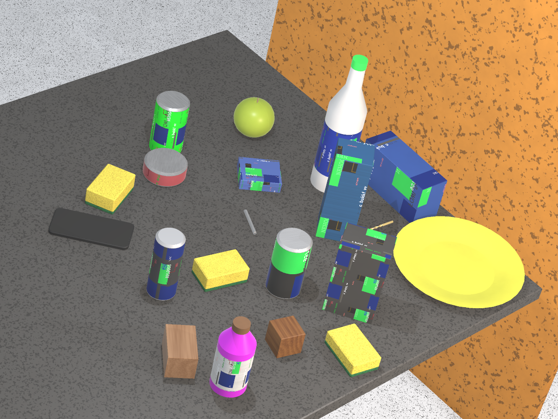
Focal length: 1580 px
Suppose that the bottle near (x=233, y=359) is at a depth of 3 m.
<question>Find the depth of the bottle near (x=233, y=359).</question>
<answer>3 m</answer>
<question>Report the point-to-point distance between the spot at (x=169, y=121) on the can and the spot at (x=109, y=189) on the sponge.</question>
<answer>Approximately 0.2 m</answer>
